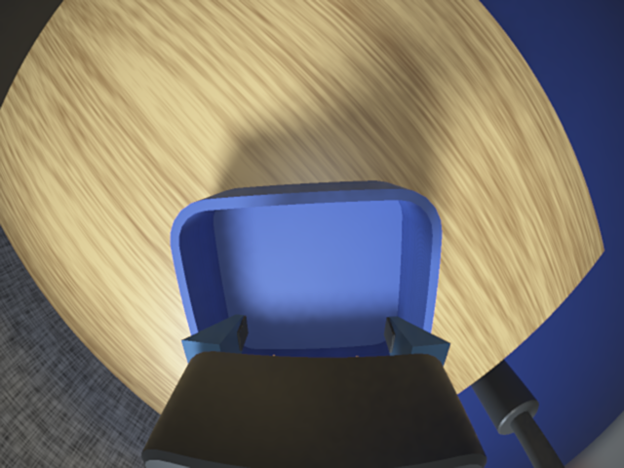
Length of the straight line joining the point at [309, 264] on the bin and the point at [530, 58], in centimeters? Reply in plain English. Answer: Around 132 centimeters, point to point.
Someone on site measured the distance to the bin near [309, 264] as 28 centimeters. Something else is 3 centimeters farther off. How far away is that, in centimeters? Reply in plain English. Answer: That would be 31 centimeters.
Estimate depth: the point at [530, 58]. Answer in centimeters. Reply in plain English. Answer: It's 80 centimeters away.
